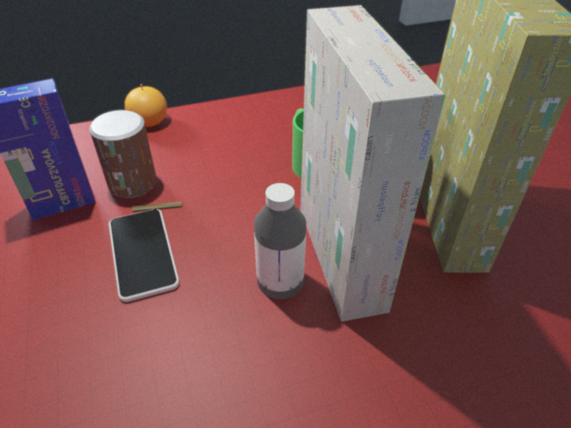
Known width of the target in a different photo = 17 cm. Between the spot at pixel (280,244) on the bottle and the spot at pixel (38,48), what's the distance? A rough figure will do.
About 295 cm
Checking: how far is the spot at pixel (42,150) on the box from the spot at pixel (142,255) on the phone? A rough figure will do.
About 19 cm
